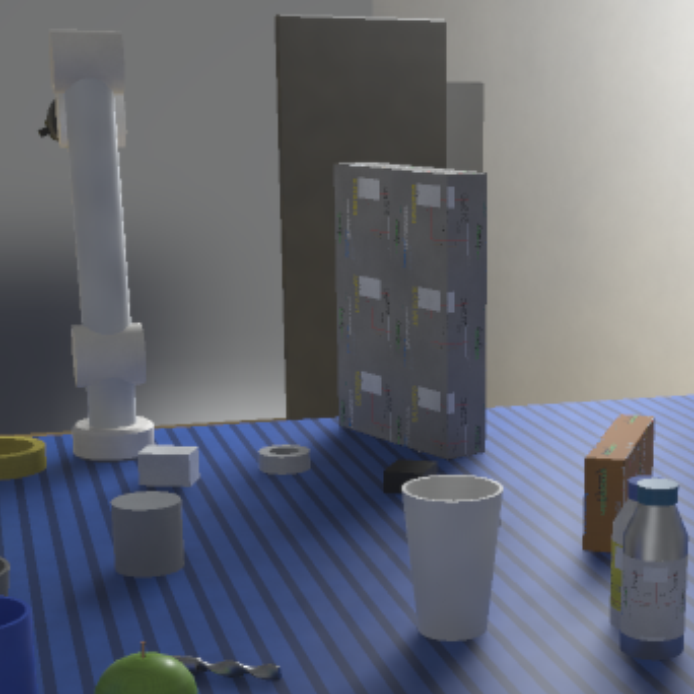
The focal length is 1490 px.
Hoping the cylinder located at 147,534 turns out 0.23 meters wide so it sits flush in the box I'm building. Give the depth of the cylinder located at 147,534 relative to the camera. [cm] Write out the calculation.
Physical span ~ 5.5 cm
Edges: (115, 535), (181, 532)
Span in pixels = sqrt((181 - 115)**2 + (535 - 532)**2) = 66 px
Depth = focal length * physical span / span in pixels = 1490 * 5.5 / 66 = 124.2 cm
